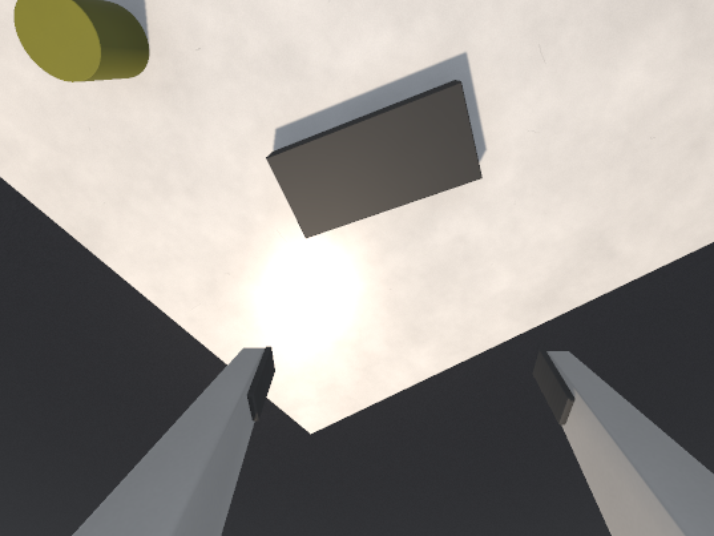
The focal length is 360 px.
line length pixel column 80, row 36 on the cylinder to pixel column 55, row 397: 183.6 centimeters
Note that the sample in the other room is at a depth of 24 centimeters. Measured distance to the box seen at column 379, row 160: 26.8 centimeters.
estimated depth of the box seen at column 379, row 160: 26.8 centimeters
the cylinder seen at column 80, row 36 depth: 21.1 centimeters
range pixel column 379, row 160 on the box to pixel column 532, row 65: 12.6 centimeters
